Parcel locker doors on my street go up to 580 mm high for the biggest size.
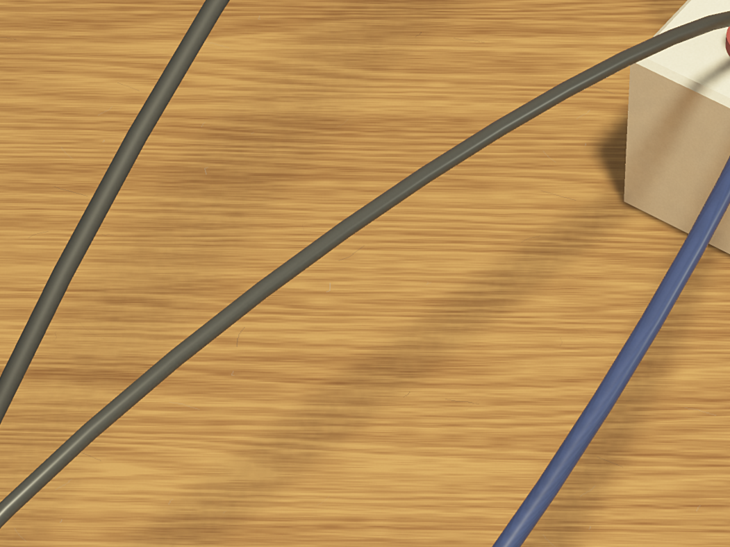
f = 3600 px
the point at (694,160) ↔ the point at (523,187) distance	69 mm
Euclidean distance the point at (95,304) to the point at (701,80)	208 mm
